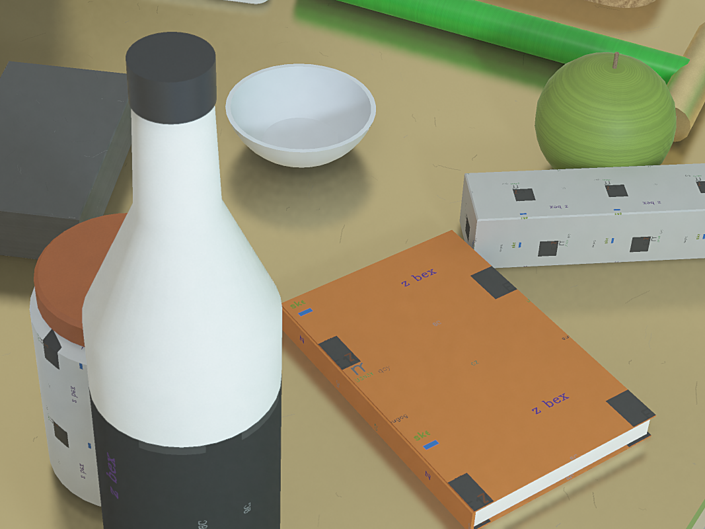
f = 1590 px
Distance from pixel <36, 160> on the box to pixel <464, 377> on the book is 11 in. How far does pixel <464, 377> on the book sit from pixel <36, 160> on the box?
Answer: 11 in
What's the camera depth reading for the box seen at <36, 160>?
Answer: 35.6 in
